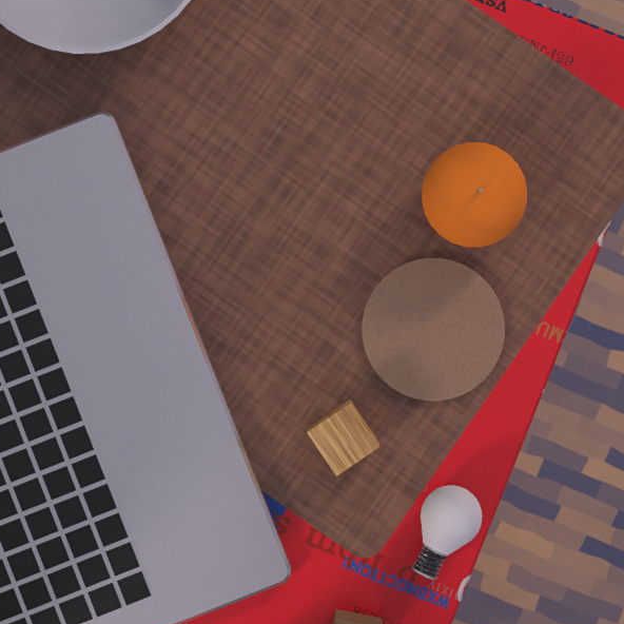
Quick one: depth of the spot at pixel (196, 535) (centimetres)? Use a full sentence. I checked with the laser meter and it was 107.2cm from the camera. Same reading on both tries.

Seen from the camera, the spot at pixel (196, 535) lies at a depth of 107.2 centimetres.

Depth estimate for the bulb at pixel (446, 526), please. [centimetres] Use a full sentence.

The distance from the camera to the bulb at pixel (446, 526) is 103.8 centimetres.

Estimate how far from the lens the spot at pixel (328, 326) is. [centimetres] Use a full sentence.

Measured from the camera, the spot at pixel (328, 326) is 108.4 centimetres away.

